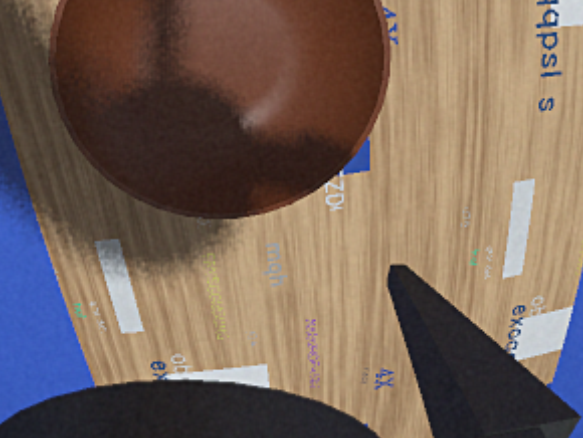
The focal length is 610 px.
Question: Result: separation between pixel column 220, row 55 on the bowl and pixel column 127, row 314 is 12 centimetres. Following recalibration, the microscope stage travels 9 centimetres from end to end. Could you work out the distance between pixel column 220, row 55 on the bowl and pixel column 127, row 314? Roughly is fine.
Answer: Based on your figure, 12 centimetres.

